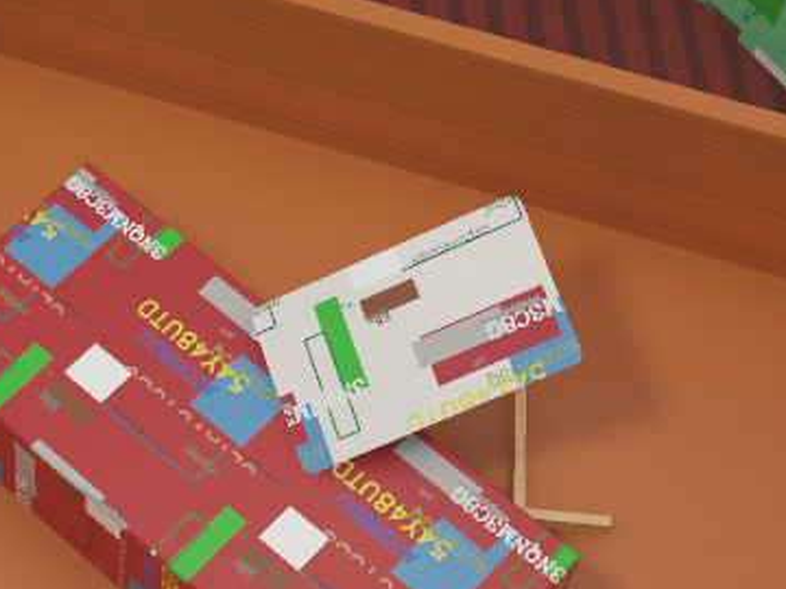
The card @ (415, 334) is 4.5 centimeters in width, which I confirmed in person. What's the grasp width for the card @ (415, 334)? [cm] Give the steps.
True size ≈ 4.5 cm (as stated)
No estimate is needed, so the answer is 4.5 cm.
